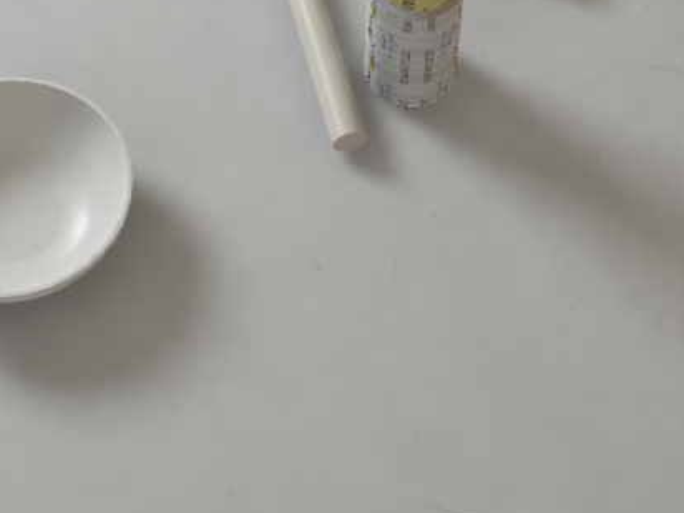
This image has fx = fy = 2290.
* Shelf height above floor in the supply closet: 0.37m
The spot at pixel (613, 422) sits 1.52m from the camera.
